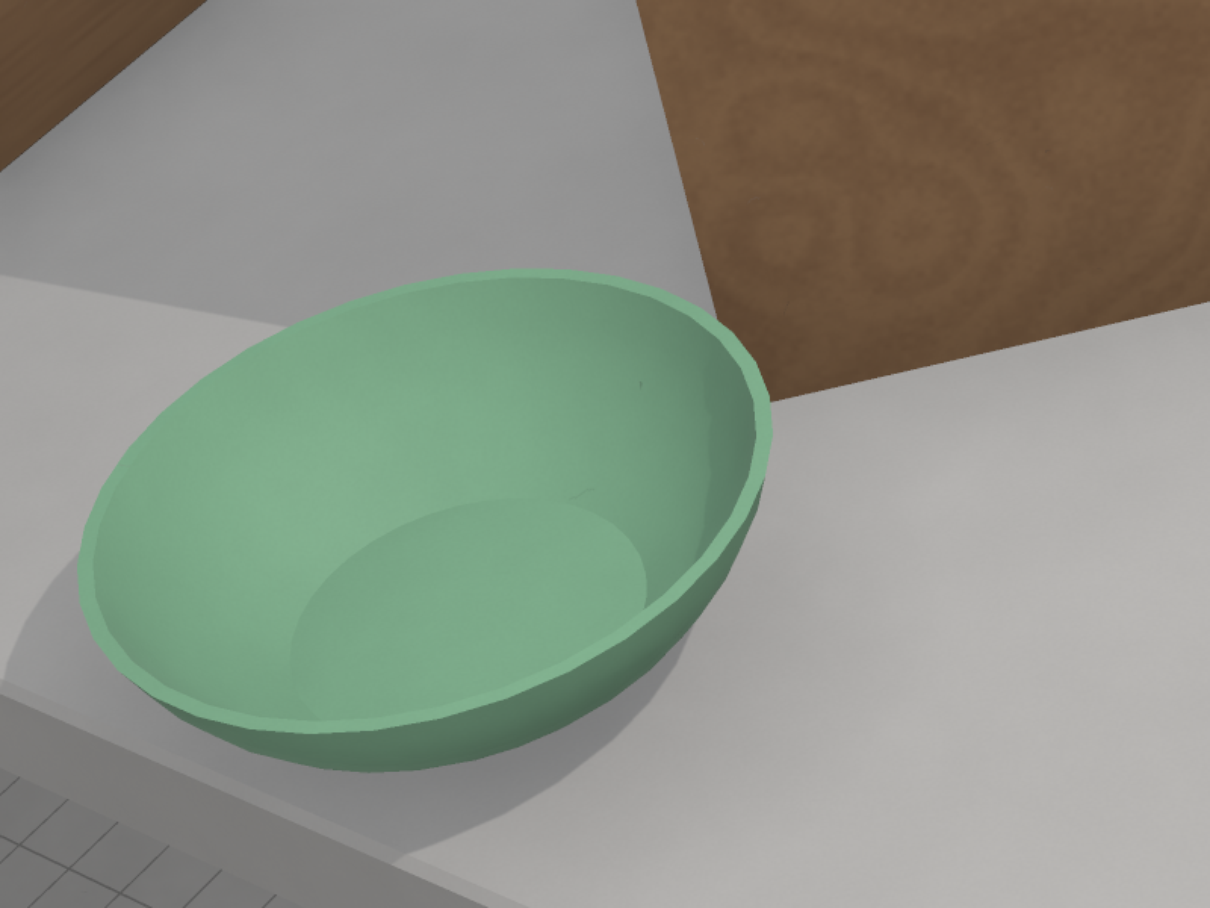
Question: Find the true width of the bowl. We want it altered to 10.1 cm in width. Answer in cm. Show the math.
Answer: Distance from the camera ≈ 55.8 cm
Edge pixels: (106, 655), (766, 391)
Size in the image = √((766 - 106)² + (655 - 391)²) = 711 px
Focal length ≈ 3150 px
Real size = distance from the camera · size in the image / focal length = 55.8 · 711 / 3150 = 12.6 cm
